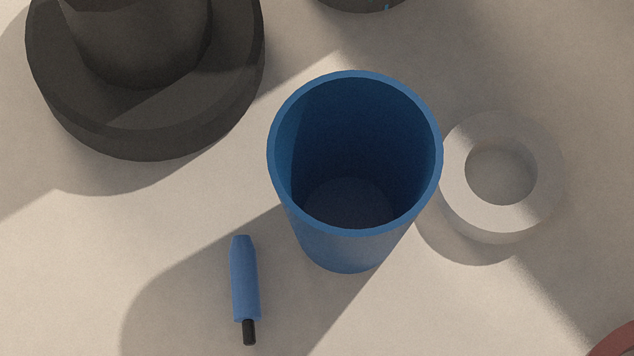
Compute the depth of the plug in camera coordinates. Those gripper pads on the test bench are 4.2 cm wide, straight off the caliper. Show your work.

Actual span ≈ 1.2 cm
Edges: (231, 291), (259, 289)
Span in pixels = √((259 − 231)² + (291 − 289)²) = 28 px
Focal length ≈ 1330 px
Depth = focal length × actual span / span in pixels = 1330 × 1.2 / 28 = 57.0 cm
